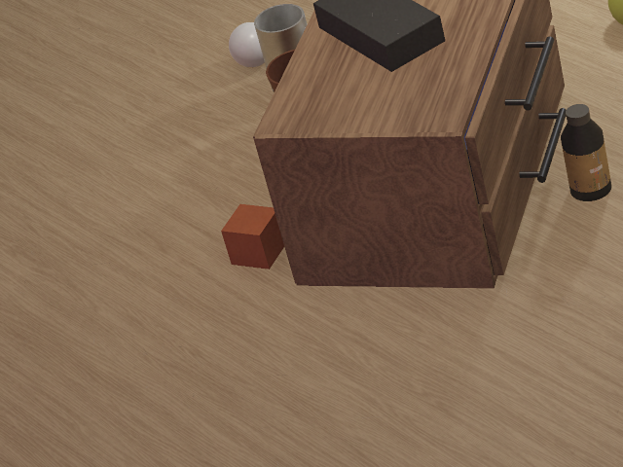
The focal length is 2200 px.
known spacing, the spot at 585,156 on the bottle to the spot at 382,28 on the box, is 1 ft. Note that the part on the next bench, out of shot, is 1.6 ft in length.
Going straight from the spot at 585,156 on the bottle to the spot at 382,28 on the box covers 1 ft.
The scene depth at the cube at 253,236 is 9.3 ft.
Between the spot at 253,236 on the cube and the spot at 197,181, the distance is 0.8 ft.
